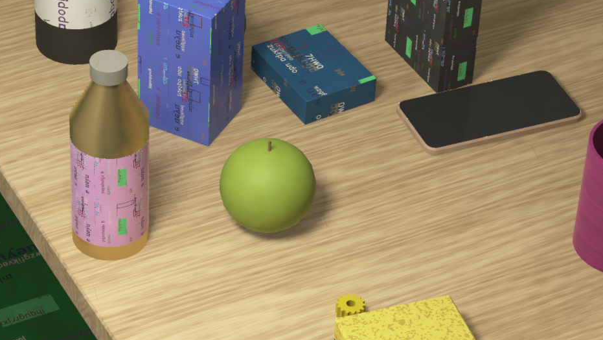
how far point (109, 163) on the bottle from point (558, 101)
Just about 46 cm.
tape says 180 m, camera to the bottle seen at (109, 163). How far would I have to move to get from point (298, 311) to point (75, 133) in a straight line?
Somewhere around 23 cm.
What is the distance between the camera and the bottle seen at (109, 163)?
About 175 cm, going by the photo. Is 180 m a typo?
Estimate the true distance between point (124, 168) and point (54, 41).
About 29 cm.
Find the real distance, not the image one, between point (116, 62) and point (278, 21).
They're about 39 cm apart.
